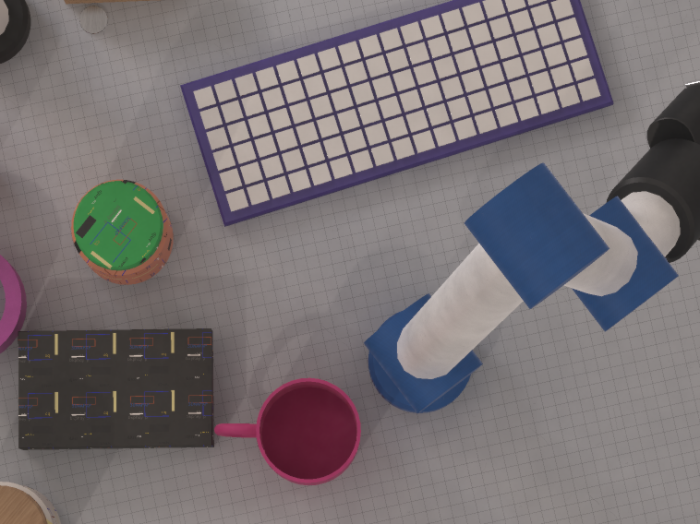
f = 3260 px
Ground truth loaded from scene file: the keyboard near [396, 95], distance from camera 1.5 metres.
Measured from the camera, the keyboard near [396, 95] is 1.5 metres away.
